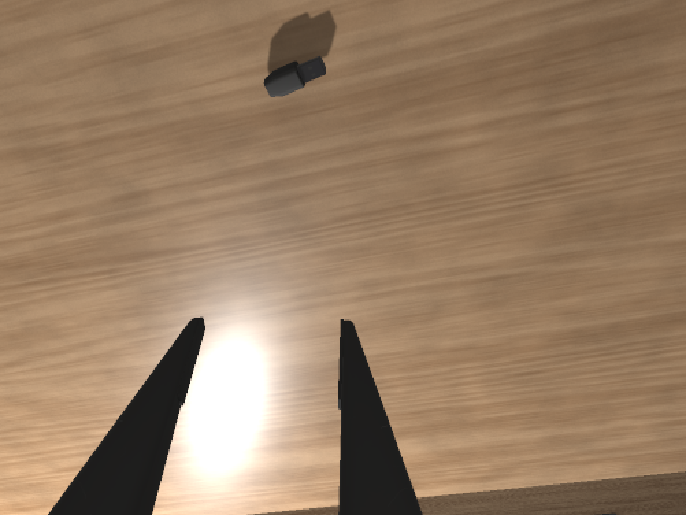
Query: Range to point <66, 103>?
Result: Seen from the camera, point <66, 103> lies at a depth of 28.3 centimetres.
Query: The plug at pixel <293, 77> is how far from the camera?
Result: The z-distance from the camera to the plug at pixel <293, 77> is 26.1 centimetres.
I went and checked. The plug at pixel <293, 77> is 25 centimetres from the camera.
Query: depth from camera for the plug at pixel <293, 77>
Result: The plug at pixel <293, 77> has a depth from the camera of 25 centimetres.
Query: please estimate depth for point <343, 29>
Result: The distance from the camera to point <343, 29> is 24.7 centimetres.
